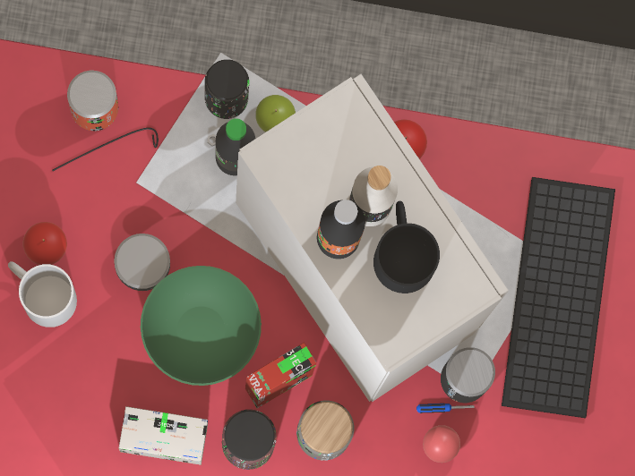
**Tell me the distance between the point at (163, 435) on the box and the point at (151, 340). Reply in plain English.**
It's about 0.15m.

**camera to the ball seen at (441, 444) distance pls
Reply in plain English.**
Estimated at 4.29m.

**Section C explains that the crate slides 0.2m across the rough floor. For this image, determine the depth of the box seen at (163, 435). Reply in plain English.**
It's about 4.25m away.

